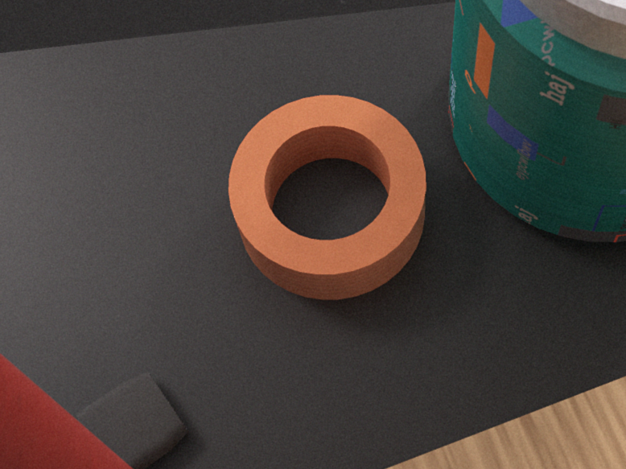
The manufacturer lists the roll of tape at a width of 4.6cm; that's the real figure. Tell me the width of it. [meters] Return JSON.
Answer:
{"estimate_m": 0.046}
